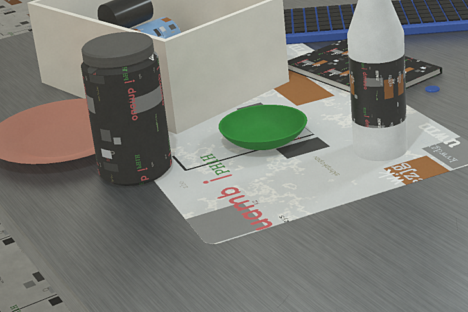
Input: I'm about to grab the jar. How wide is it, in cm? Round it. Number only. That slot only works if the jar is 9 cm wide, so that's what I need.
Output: 8
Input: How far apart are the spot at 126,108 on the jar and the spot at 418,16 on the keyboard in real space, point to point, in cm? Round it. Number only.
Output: 60
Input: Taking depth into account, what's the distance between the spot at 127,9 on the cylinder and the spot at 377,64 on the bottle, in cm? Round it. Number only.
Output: 44
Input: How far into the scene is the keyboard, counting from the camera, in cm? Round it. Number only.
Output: 143
